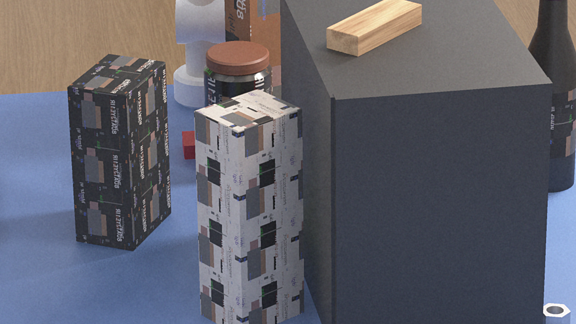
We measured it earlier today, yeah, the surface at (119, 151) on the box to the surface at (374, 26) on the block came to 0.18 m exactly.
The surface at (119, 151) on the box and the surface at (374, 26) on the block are 0.18 m apart.
